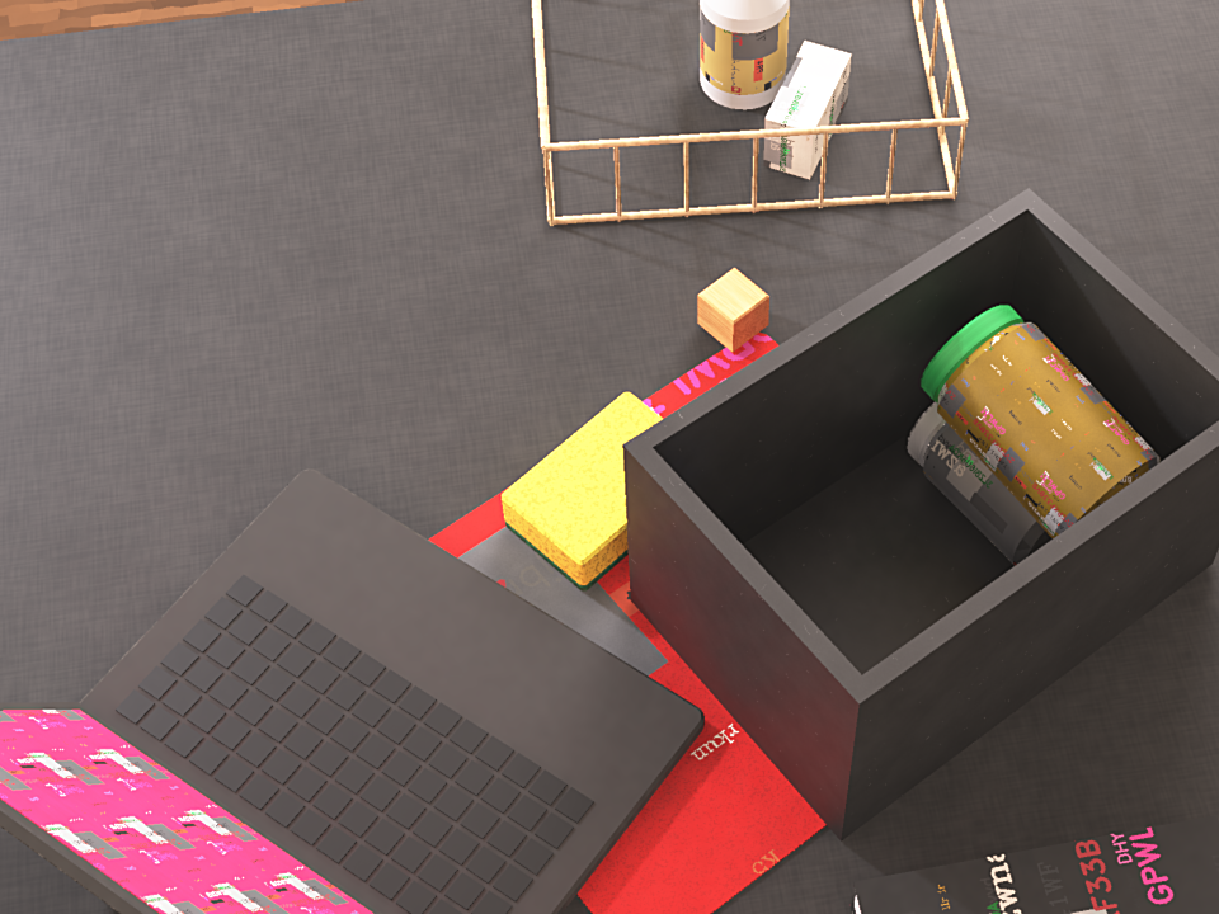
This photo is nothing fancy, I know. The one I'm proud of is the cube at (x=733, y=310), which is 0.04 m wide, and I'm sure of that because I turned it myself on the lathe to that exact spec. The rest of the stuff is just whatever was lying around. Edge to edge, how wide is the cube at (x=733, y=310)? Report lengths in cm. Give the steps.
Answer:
Actual size ≈ 4.0 cm, as given
There's nothing to calculate: the width is 4.0 cm.
